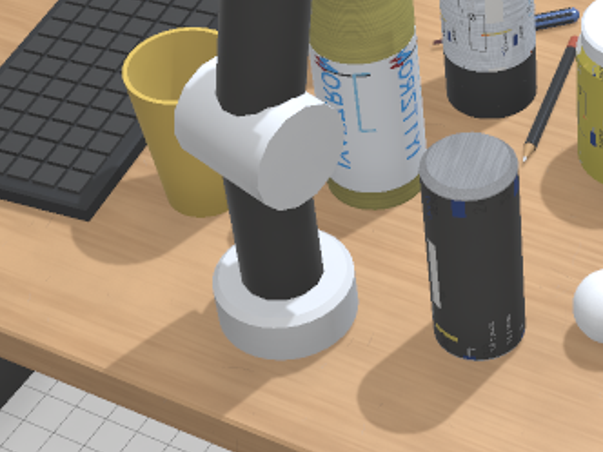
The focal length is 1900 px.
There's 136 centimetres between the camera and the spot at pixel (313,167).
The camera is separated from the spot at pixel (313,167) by 136 centimetres.
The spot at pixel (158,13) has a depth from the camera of 176 centimetres.
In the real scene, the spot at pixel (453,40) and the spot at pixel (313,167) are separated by 29 centimetres, point to point.
